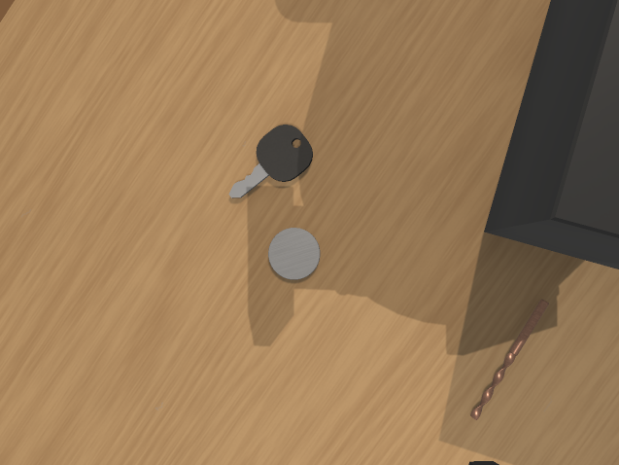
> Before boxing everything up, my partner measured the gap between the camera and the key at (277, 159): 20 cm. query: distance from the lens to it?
20 cm
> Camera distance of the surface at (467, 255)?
Around 19 cm
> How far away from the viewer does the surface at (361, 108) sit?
Around 20 cm
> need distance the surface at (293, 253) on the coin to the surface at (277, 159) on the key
Around 3 cm
